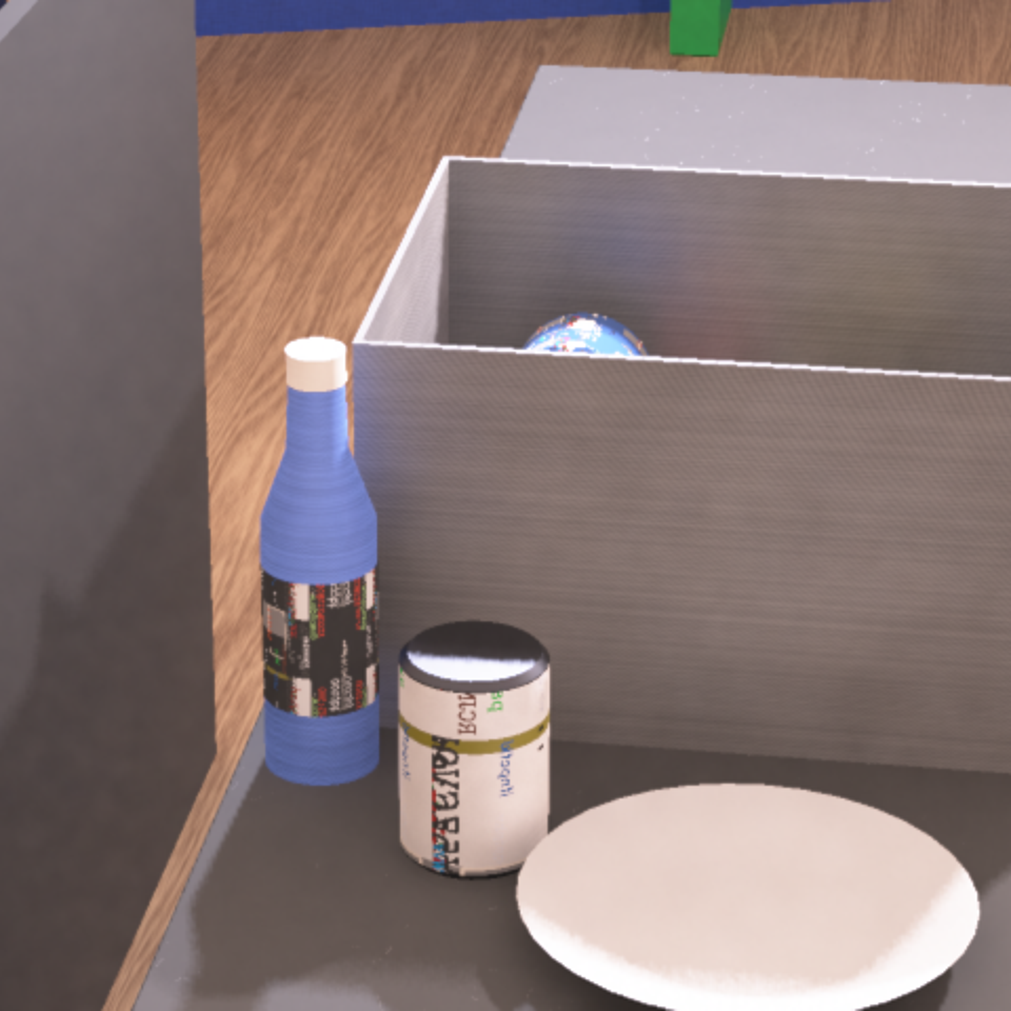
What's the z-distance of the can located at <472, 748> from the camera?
1.73 metres
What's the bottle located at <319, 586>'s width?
0.06 metres
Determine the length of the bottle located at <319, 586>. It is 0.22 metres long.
0.22 metres
